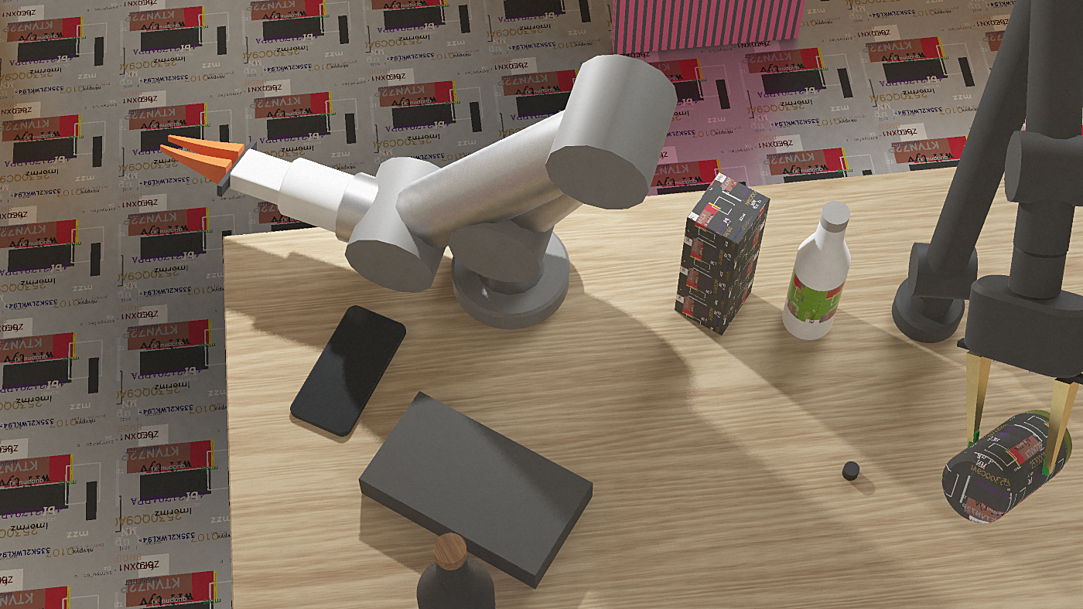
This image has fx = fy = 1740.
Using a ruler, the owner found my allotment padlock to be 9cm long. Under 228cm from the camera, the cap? Yes
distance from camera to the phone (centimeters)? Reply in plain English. 201cm from the camera.
